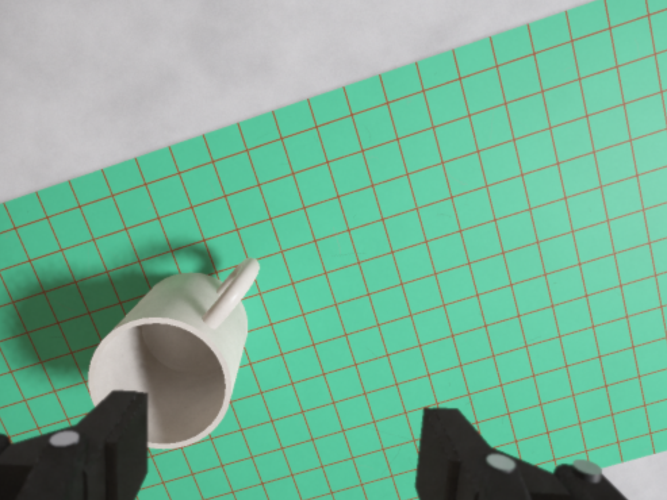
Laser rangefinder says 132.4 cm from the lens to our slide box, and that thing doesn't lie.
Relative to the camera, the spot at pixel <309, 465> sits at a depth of 38.6 cm.
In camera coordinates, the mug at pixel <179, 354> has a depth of 35.7 cm.
